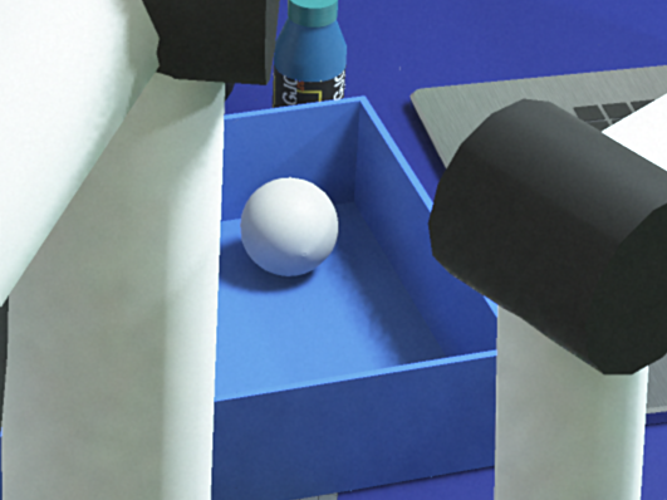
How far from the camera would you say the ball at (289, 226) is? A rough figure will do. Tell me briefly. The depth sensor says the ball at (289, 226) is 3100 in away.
That 3100 in doesn't fit this picture. I'd estimate 65 in.

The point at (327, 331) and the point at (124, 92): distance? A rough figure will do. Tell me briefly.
Close to 27 in.

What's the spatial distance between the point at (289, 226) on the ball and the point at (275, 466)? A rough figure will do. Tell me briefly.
It comes to 8 in.

